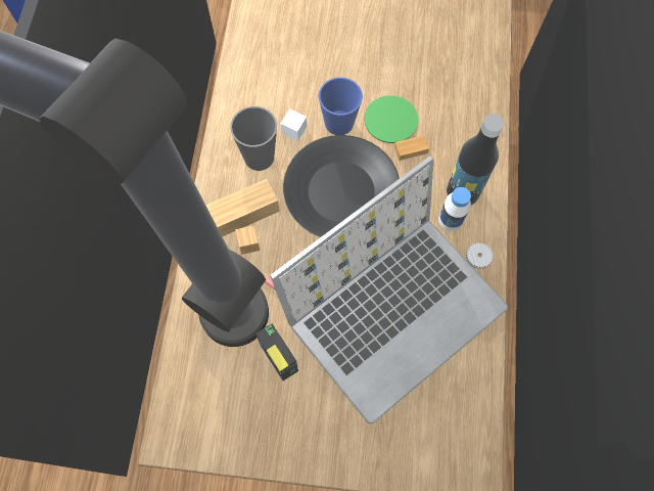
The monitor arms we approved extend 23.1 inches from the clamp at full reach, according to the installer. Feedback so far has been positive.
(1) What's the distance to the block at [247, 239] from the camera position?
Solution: The camera is 45 inches from the block at [247, 239].
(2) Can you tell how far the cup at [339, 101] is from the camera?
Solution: Around 49.2 inches.
